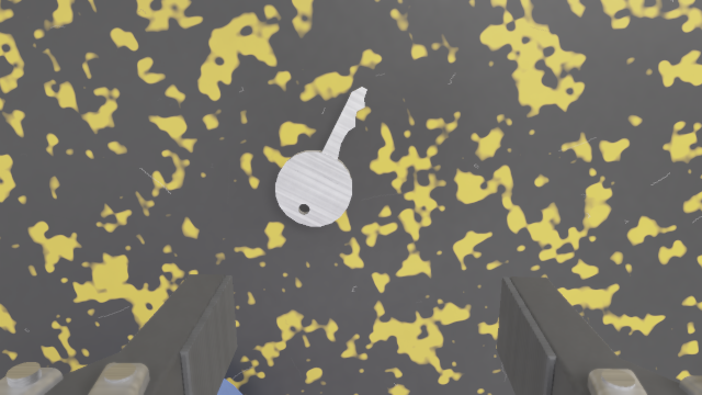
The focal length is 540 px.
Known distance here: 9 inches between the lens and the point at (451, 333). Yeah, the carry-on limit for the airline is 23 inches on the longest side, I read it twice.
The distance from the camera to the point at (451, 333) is 9 inches.
